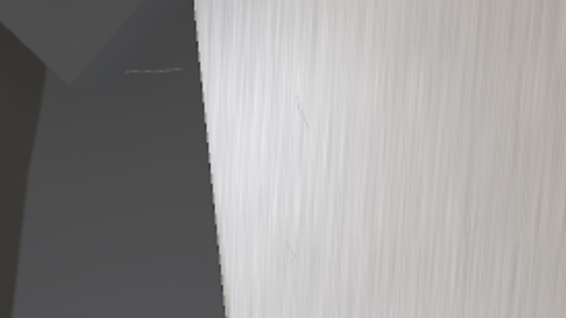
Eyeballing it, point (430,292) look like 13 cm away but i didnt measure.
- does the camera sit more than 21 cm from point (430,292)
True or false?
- true
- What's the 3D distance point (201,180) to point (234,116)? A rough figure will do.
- 2 cm
